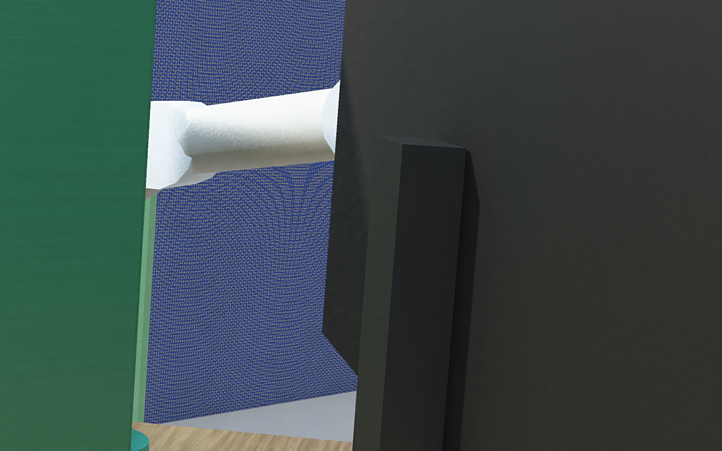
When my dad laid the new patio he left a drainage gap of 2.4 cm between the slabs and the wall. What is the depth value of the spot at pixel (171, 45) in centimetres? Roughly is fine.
449 cm.

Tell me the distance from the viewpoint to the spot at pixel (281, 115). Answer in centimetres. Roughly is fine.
123 cm.

